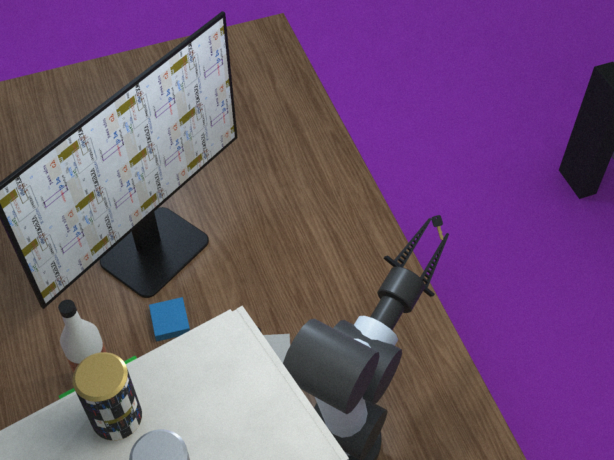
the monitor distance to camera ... 180.7 cm
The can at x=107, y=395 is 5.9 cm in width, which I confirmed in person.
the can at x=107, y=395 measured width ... 5.9 cm
